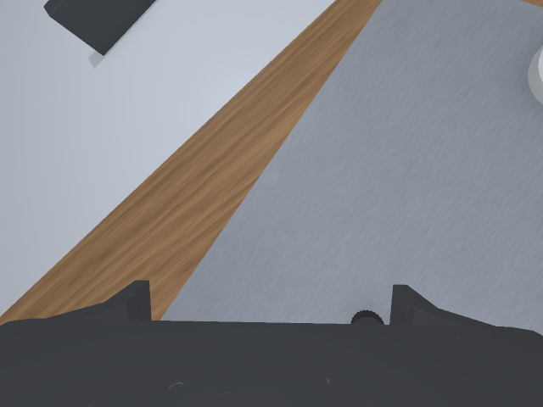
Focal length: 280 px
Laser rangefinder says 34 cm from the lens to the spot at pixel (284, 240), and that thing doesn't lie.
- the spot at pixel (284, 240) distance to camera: 34 cm
